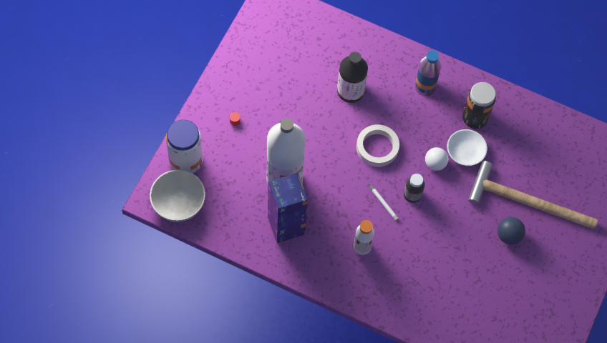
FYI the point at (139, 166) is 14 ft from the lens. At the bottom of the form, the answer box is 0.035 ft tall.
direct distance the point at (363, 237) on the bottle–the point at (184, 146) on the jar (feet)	1.6
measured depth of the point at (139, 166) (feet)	14
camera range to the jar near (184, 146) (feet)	10.1
